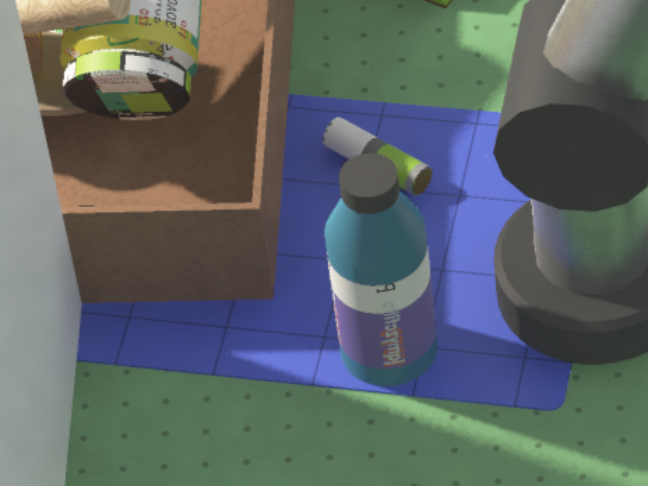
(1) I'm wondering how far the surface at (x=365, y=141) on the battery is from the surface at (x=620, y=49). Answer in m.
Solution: 0.28 metres.
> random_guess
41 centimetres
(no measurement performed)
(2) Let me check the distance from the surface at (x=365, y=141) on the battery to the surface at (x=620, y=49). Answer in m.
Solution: 0.28 metres.
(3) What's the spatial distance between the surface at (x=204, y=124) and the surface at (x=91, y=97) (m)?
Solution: 0.09 metres.
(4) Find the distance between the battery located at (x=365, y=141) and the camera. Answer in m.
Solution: 2 metres.
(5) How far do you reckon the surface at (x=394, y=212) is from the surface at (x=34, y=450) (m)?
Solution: 0.22 metres.
